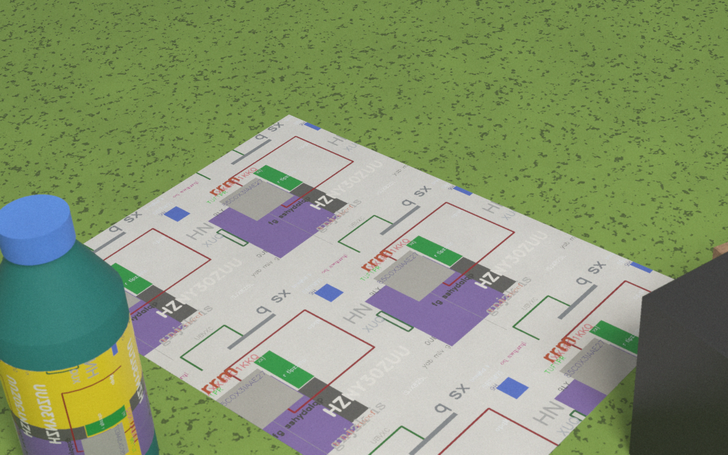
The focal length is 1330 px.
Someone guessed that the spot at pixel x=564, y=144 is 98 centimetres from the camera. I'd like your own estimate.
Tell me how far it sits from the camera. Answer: 80 centimetres
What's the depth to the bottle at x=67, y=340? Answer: 53.3 centimetres
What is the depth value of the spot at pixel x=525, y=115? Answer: 82.9 centimetres
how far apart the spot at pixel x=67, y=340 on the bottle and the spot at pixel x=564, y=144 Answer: 37.1 centimetres
